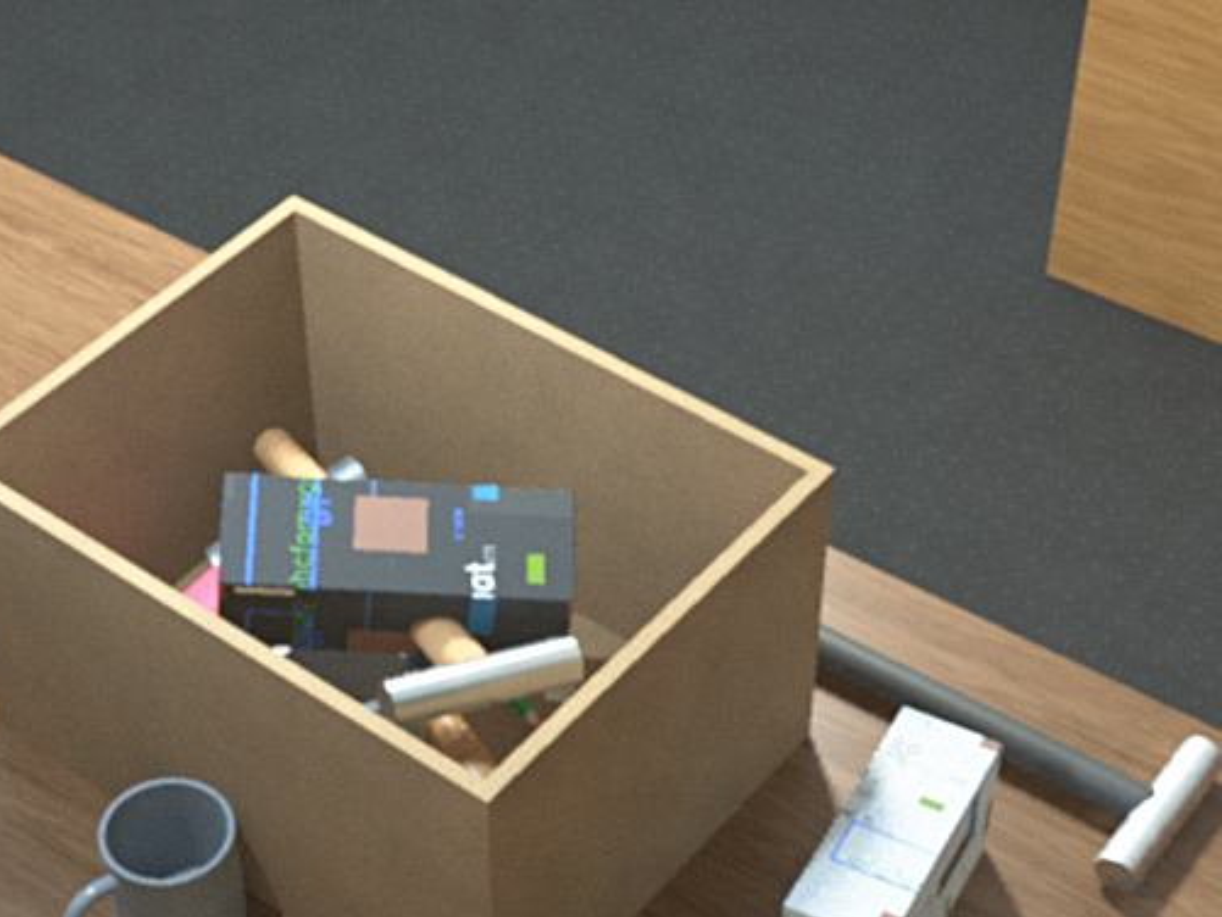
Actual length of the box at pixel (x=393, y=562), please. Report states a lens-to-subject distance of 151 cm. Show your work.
Distance from the camera: about 151.0 cm (given)
Opposite edges: (221, 558), (574, 577)
Apparent size = sqrt((574 - 221)^2 + (577 - 558)^2) = 354 px
Focal length: about 2720 px
Real size = distance from the camera * apparent size / focal length = 151.0 * 354 / 2720 = 19.7 cm
